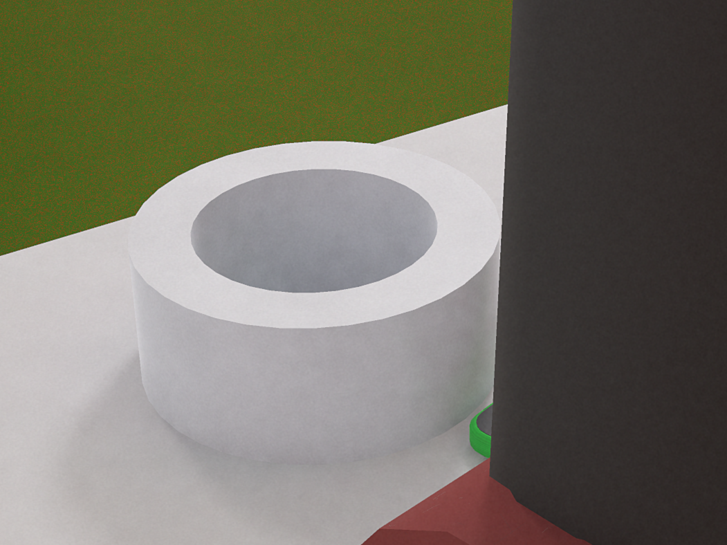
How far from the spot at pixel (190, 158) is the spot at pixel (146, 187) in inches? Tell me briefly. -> They're about 3.4 inches apart.
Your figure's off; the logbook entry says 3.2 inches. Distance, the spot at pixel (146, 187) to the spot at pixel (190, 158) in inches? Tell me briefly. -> 3.2 inches
